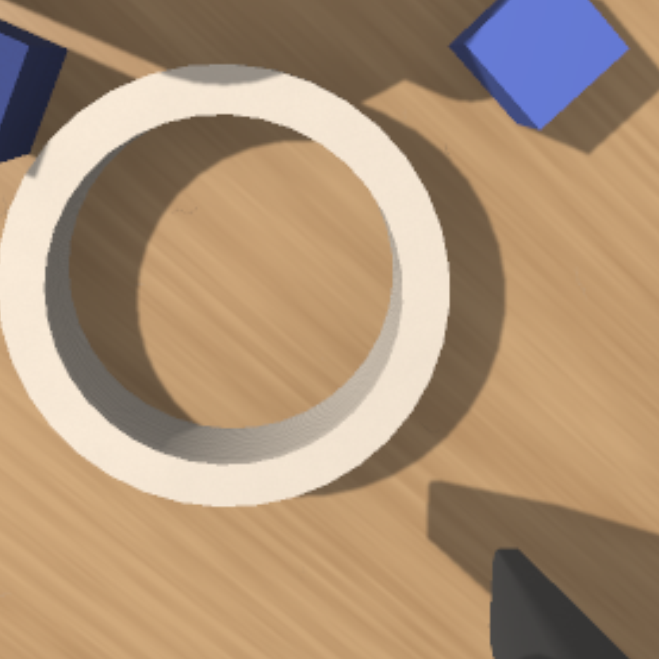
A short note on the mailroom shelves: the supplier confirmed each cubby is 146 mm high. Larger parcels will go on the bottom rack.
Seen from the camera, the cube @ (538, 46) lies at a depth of 210 mm.
